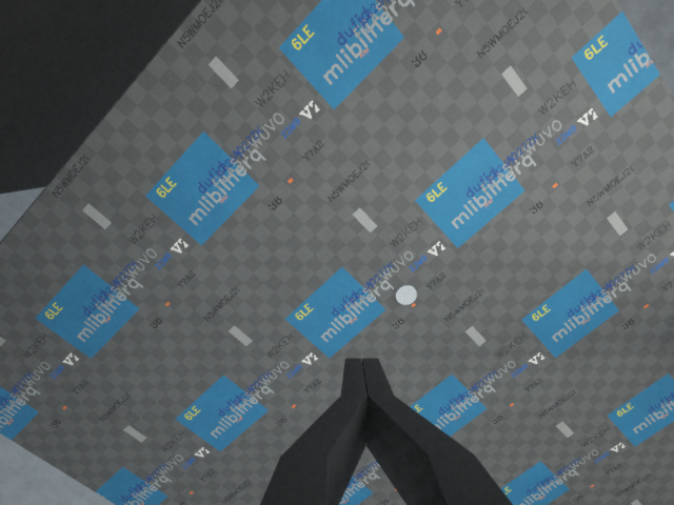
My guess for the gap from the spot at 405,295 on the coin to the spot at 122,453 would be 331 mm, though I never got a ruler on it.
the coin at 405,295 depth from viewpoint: 369 mm.
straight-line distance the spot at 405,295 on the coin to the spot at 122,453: 374 mm.
